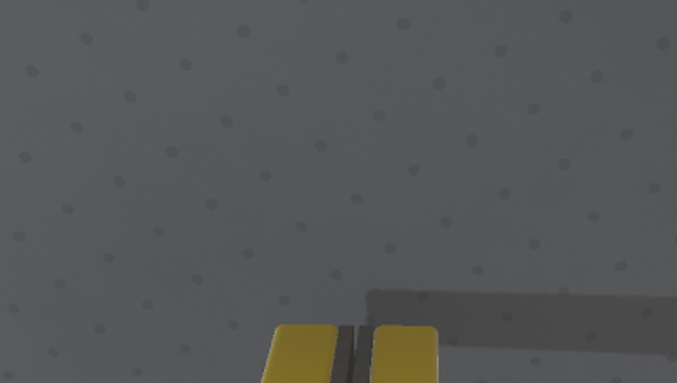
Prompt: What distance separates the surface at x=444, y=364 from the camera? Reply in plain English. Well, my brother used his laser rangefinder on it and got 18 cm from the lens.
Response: It's 18 cm away.

